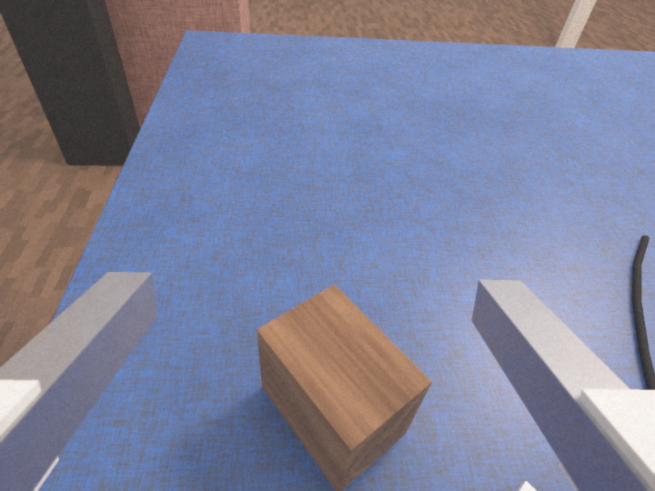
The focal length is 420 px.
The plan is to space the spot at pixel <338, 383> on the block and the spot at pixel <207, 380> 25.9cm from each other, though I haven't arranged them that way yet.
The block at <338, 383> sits 20.4cm from the camera.
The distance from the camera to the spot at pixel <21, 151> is 157.2cm.
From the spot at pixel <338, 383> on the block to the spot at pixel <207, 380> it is 10.6cm.
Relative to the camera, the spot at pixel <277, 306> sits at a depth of 31.2cm.
